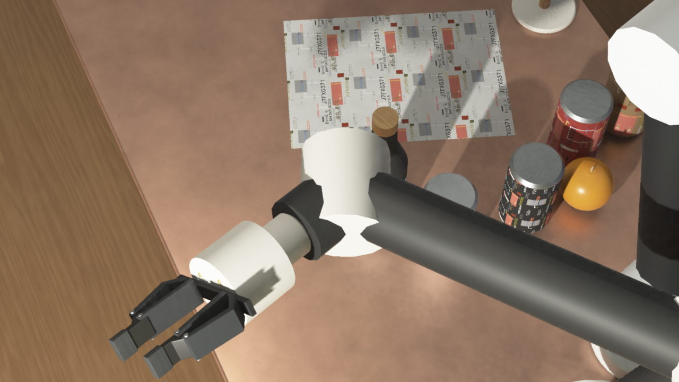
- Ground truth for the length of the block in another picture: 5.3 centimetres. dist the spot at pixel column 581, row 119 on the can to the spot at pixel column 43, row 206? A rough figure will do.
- I'd say 126 centimetres.
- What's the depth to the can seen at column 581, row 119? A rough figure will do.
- The depth is 151 centimetres.
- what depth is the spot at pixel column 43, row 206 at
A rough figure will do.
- The spot at pixel column 43, row 206 sits about 241 centimetres away.
